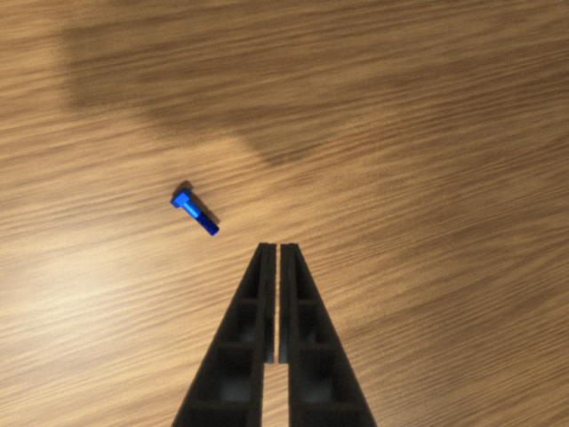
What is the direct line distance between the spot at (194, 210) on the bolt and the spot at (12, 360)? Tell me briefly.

Roughly 9.3cm.

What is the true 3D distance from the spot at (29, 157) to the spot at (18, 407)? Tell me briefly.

Around 10.3cm.

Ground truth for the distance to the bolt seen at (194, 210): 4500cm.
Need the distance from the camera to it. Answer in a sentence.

About 17.4cm, going by the photo. Is 4500cm a typo?

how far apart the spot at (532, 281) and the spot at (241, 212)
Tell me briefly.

Somewhere around 17.6cm.

